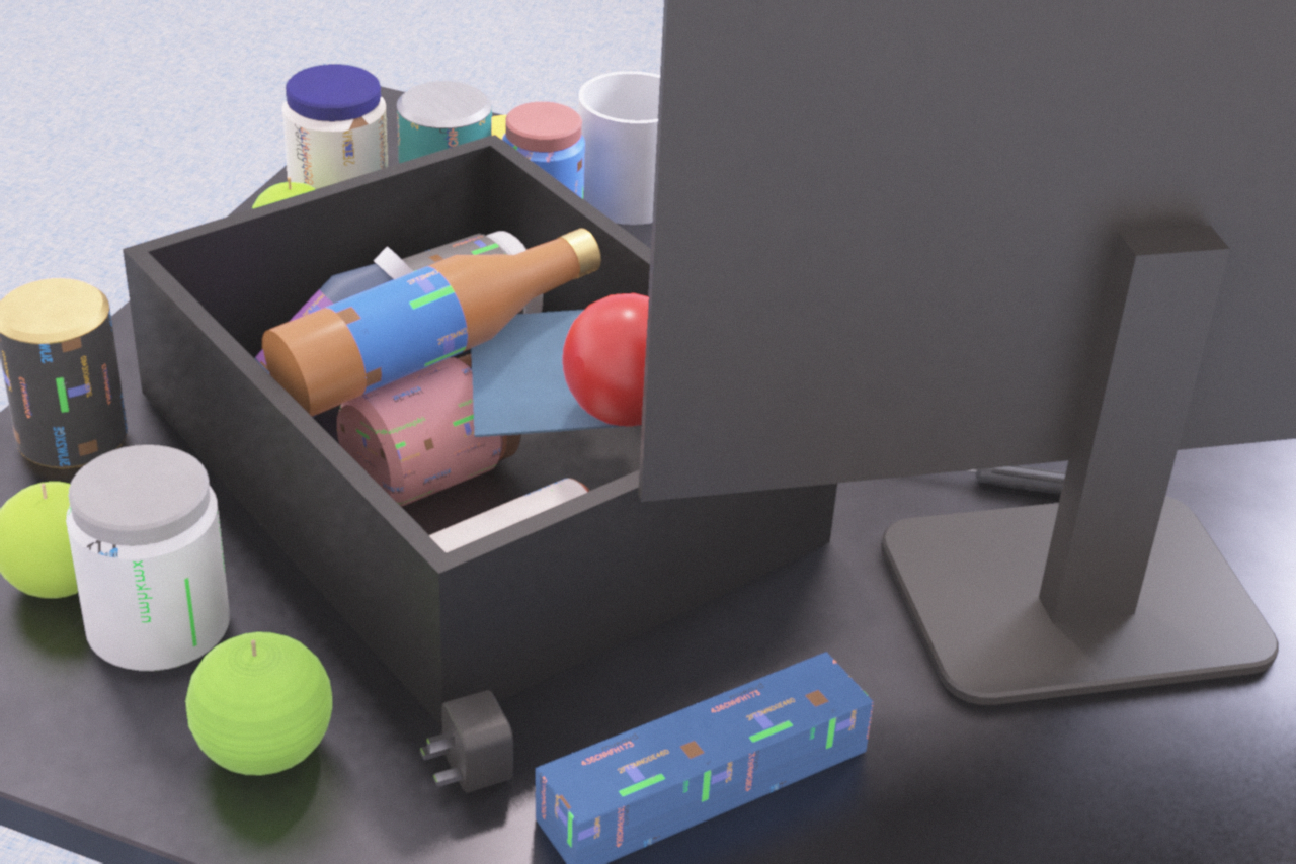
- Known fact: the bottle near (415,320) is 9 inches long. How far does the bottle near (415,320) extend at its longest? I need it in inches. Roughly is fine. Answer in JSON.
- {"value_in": 9}
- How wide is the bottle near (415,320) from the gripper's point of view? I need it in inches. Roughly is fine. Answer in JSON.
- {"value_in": 2}
